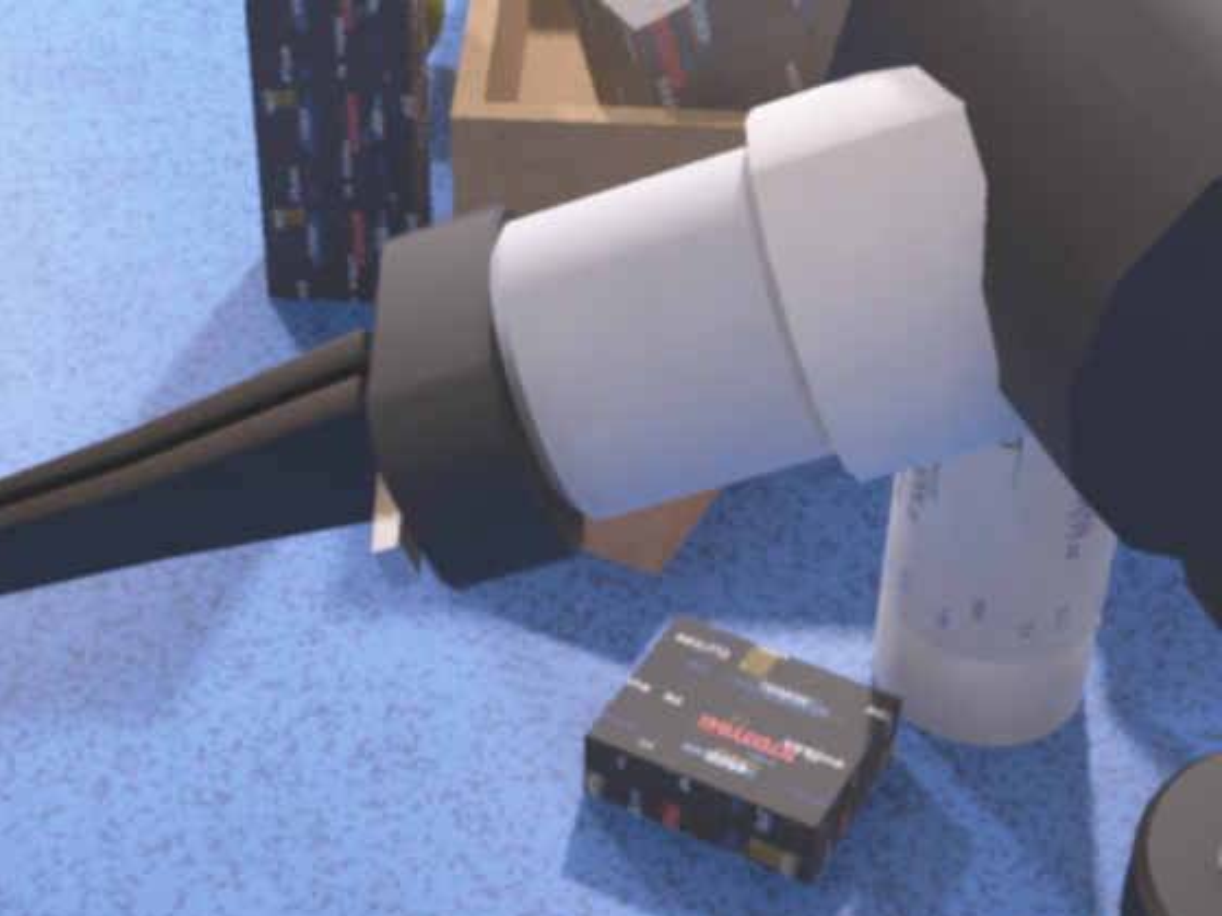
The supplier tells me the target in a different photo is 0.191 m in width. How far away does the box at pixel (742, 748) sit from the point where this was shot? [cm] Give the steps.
Actual size ≈ 8.9 cm
Edge pixels: (619, 693), (865, 796)
Apparent size = √((865 - 619)² + (796 - 693)²) = 267 px
Focal length ≈ 2430 px
Distance = focal length · actual size / apparent size = 2430 · 8.9 / 267 = 81.0 cm
